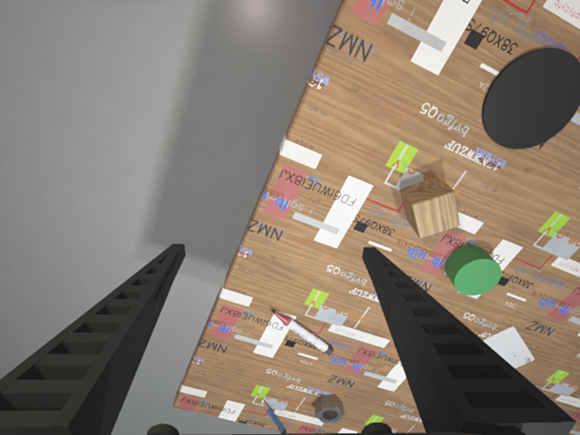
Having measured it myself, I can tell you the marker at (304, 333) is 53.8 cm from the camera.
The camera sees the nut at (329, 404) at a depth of 61.7 cm.
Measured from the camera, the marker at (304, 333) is 53.8 cm away.
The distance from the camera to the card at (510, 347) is 57.8 cm.
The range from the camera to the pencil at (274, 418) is 65.1 cm.
